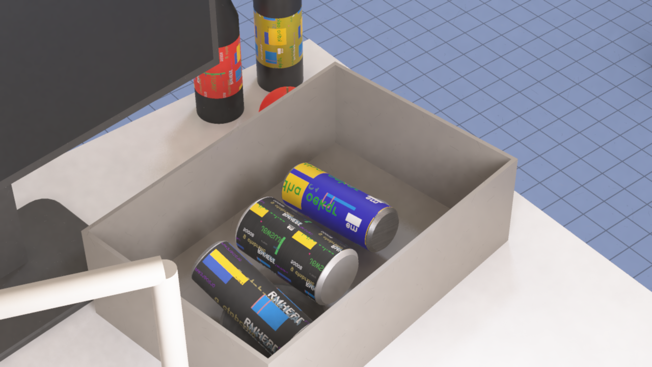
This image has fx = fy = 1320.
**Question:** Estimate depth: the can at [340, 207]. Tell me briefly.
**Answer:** About 1.42 metres from the camera.

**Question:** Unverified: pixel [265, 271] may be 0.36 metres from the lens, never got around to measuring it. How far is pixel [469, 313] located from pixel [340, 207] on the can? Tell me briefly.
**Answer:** About 0.18 metres, straight-line.

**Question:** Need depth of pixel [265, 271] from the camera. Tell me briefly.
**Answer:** Around 1.43 metres.

